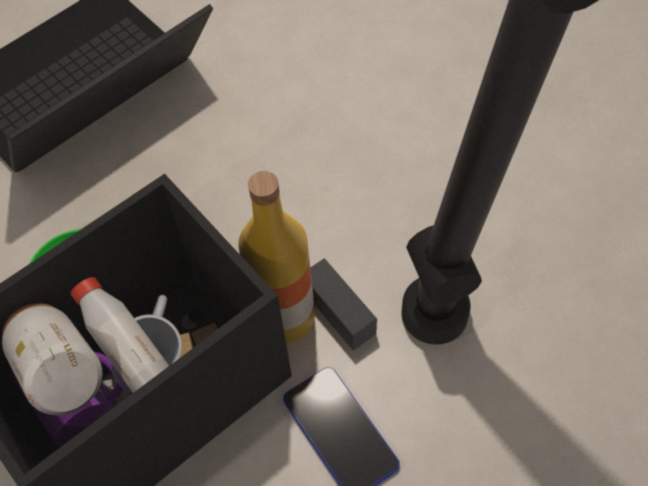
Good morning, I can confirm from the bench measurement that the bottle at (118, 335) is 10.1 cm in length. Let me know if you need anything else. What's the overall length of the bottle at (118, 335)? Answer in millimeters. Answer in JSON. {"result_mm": 101}
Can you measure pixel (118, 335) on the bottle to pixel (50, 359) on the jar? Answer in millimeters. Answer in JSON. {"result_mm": 61}
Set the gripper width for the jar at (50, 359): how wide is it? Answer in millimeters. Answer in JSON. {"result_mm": 57}
